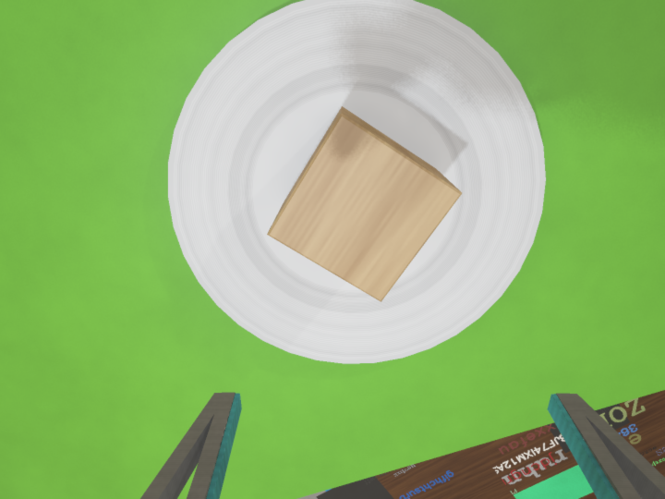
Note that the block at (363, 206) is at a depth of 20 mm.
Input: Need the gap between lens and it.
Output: Roughly 20cm. The 20 mm figure must have the wrong number or unit.
